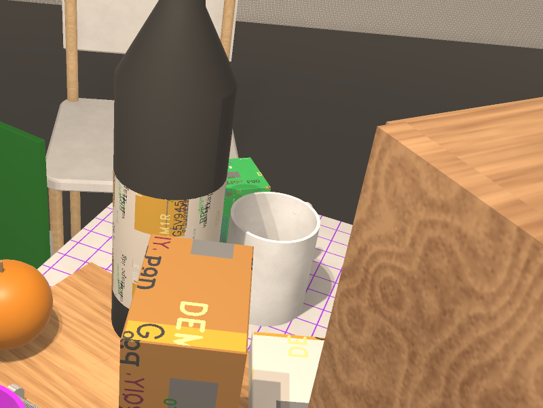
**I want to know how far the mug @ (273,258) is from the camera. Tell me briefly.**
Maybe 0.575 m.

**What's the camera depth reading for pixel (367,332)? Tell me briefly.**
The camera is 0.361 m from pixel (367,332).

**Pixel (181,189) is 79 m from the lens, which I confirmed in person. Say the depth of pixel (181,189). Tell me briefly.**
Roughly 0.485 m. The 79 m figure must have the wrong number or unit.

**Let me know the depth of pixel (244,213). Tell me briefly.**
0.631 m from the camera.

